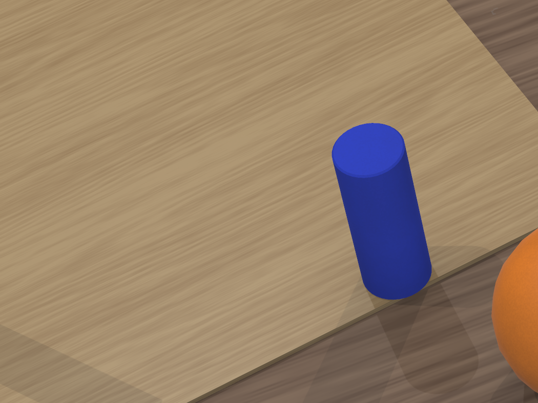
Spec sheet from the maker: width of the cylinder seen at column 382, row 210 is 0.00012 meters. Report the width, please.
About 0.028 meters, going by the photo. Is 0.00012 meters a typo?
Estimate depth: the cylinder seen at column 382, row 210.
1.092 meters
